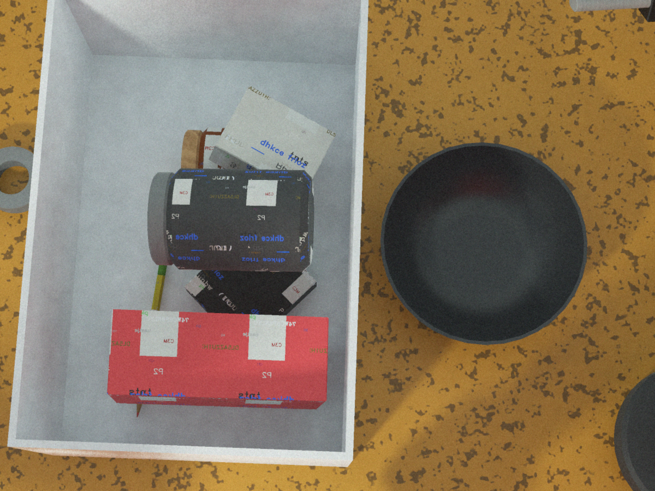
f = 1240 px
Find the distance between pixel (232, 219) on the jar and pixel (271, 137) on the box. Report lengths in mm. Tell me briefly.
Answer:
About 110 millimetres, straight-line.
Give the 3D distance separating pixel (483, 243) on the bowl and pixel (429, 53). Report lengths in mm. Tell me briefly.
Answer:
About 191 millimetres apart.
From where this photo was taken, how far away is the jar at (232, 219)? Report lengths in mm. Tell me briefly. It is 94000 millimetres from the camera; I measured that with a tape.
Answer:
That 94000 millimetres doesn't fit this picture. I'd estimate 961 millimetres.
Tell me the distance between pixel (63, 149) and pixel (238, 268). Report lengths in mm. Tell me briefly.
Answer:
199 millimetres
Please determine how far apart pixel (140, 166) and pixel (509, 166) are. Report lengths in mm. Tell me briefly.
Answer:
It's about 339 millimetres.
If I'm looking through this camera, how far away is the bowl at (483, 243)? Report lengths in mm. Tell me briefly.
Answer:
Depth: 1138 millimetres.
